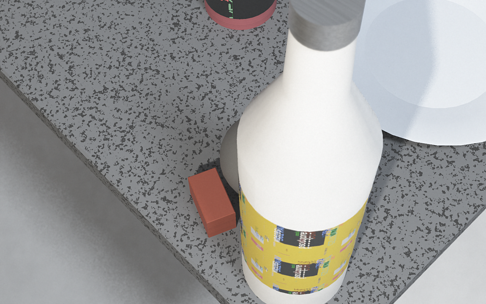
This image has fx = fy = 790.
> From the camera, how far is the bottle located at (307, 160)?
0.375 m
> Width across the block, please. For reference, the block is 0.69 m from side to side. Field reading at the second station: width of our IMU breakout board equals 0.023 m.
0.69 m can't be right. It looks like about 0.025 m.
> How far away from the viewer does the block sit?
0.566 m
